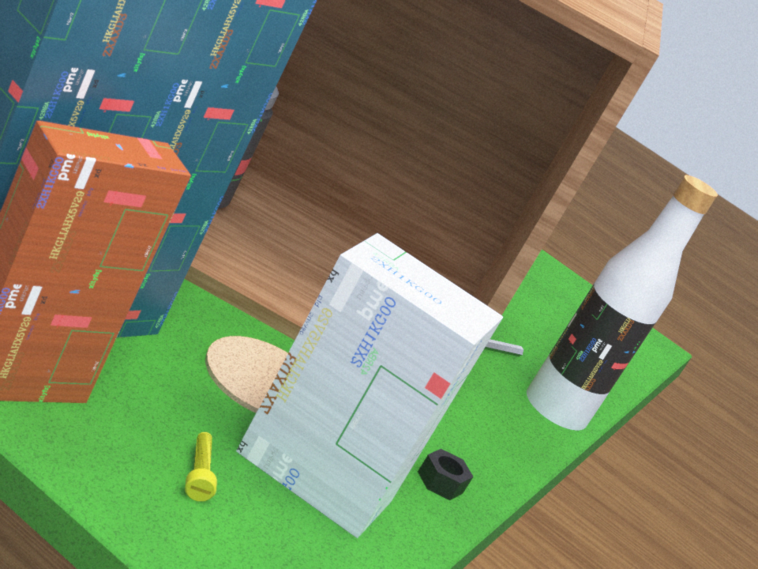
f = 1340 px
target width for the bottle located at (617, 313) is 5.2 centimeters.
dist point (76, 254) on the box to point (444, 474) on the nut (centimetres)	32
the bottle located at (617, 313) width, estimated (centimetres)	5.9
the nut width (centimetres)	3.5
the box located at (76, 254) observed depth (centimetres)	77.8
